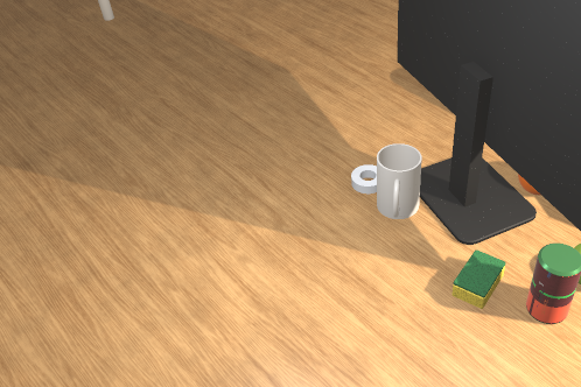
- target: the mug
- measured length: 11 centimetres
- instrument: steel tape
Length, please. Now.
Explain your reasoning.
Actual span ≈ 11.0 cm (as stated)
So the length is 11.0 cm.
